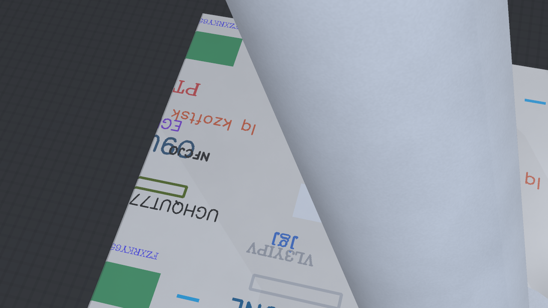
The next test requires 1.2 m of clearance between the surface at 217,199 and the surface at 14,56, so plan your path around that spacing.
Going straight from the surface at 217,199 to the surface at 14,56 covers 1.359 m.
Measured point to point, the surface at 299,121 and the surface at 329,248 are 0.488 m apart.
